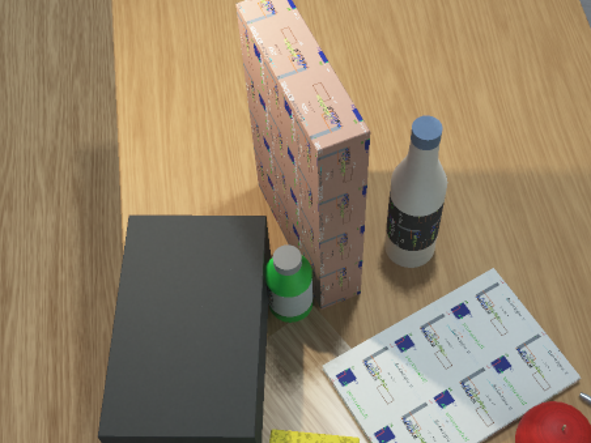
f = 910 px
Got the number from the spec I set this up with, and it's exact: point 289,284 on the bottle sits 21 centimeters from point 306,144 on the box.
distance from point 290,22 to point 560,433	47.5 centimeters
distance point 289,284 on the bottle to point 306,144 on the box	21 centimeters
